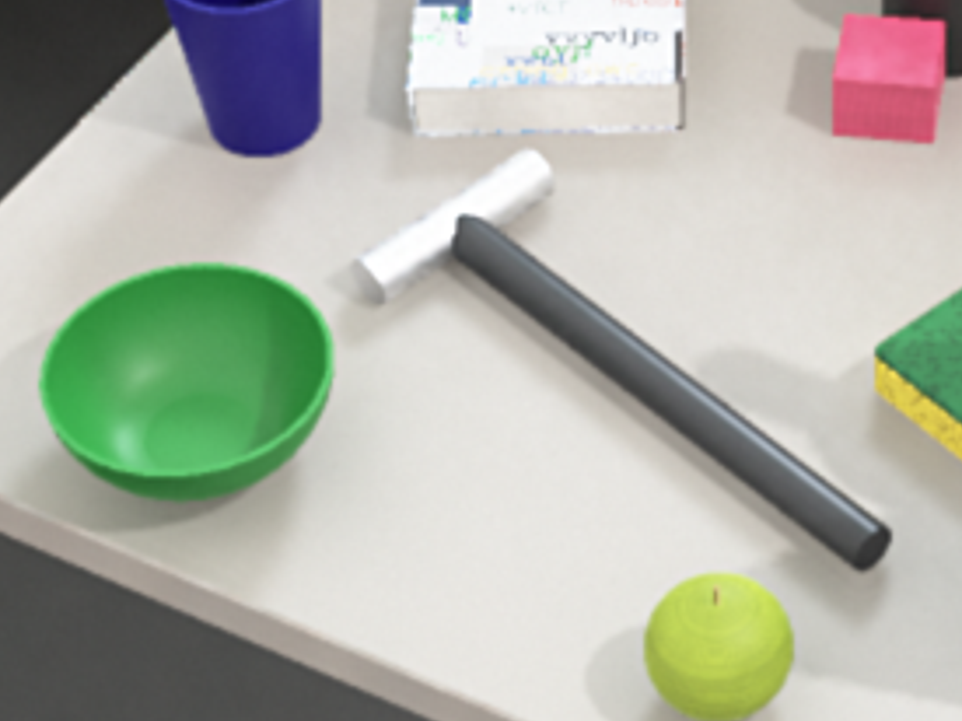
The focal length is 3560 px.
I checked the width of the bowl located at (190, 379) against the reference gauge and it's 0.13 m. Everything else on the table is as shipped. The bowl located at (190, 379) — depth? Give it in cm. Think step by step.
Physical span = 13.0 cm, as given
Edge pixels: (40, 381), (330, 381)
Span in pixels = 330 - 40 = 290 px
Distance from the camera = focal length * physical span / span in pixels = 3560 * 13.0 / 290 = 159.6 cm
